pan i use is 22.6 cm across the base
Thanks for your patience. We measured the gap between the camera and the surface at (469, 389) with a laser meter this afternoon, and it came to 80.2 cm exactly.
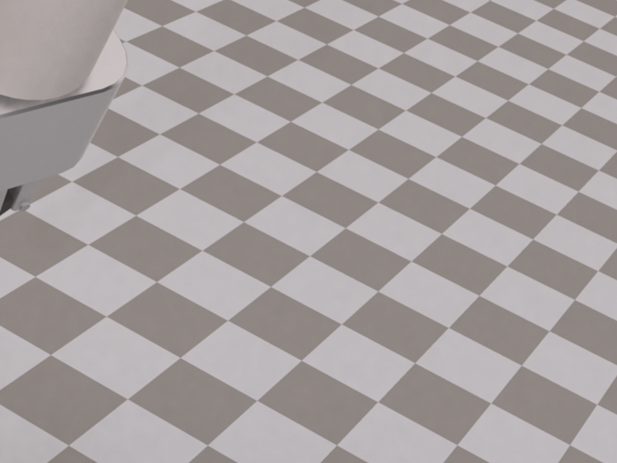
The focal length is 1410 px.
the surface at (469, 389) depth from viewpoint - 80.2 cm
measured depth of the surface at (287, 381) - 76.7 cm
